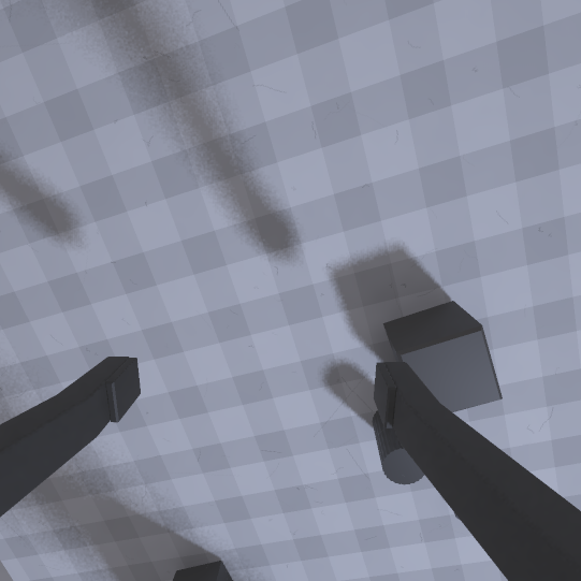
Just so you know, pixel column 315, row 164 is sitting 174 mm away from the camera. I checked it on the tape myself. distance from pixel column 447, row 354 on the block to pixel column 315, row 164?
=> 106 mm
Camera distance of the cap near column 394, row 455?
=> 174 mm
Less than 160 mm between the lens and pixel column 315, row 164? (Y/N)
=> N
